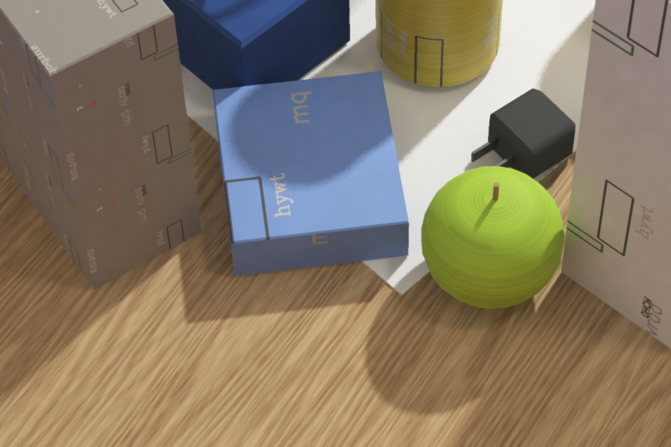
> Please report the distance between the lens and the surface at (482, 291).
roughly 88 cm
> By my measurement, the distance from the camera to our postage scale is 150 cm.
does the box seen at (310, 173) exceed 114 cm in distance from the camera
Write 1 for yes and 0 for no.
0
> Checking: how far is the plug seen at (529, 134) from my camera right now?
roughly 94 cm
